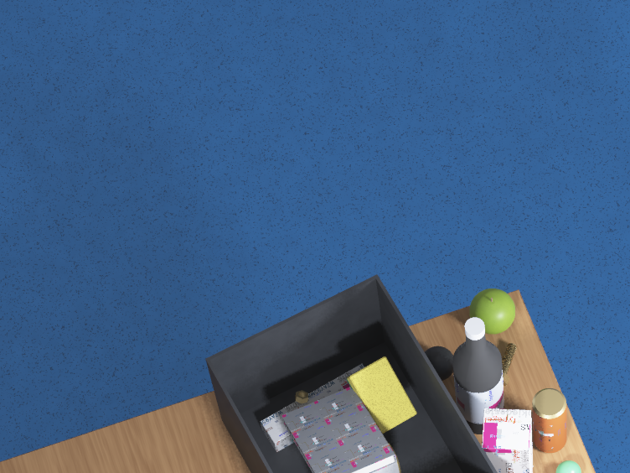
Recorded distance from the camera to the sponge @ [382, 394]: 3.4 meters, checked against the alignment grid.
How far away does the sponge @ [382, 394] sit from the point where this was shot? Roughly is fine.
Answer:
3.4 meters
